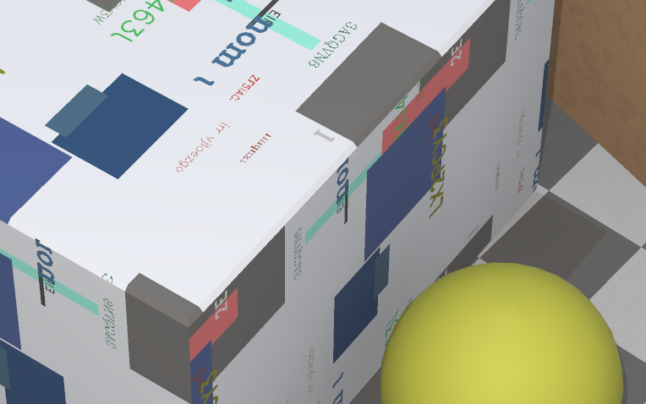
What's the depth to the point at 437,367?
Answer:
Around 47.1 centimeters.
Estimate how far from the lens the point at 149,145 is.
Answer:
Around 45.7 centimeters.
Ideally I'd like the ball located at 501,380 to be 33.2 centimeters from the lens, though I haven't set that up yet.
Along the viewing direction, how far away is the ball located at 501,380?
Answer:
Around 46.7 centimeters.
